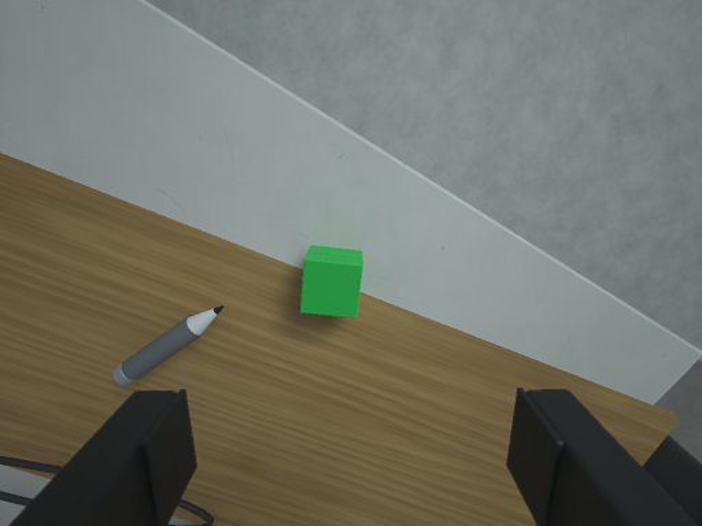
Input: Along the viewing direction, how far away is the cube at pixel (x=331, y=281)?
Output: Close to 18.9 cm.
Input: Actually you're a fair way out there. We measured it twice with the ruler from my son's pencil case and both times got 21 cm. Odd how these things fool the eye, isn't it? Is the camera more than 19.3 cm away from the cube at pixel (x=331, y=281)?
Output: Yes
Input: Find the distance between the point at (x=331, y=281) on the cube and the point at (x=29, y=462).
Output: It comes to 30 cm.
